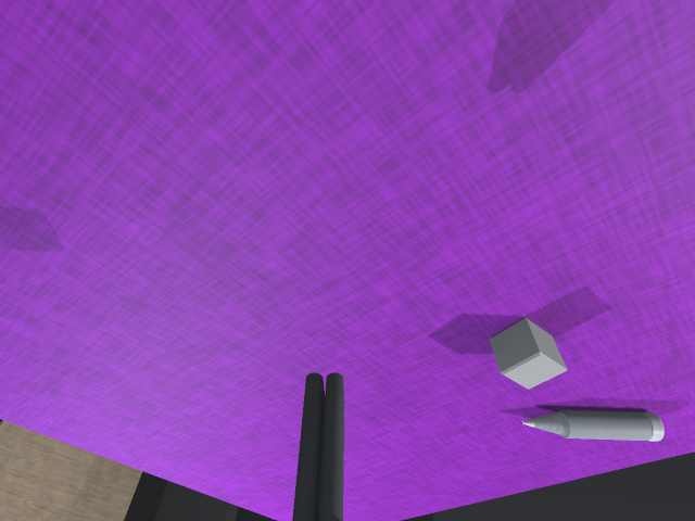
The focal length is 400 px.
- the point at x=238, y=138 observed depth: 6 inches
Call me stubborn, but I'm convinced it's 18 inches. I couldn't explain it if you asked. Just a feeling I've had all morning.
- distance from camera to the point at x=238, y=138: 6 inches
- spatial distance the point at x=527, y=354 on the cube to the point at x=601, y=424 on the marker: 5 inches
